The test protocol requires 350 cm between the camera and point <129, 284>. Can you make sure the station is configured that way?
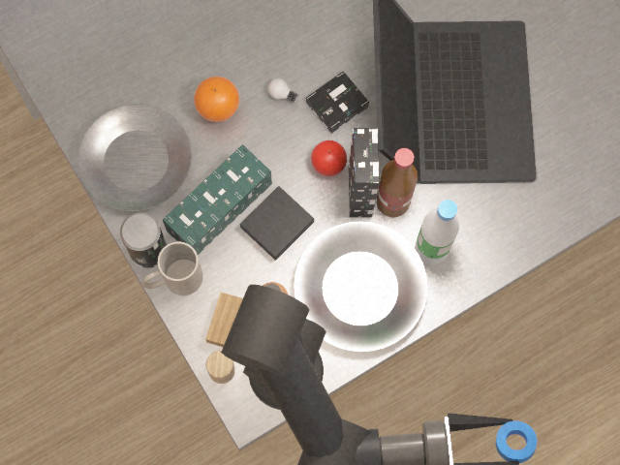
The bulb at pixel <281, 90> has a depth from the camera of 214 cm.
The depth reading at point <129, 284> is 277 cm.
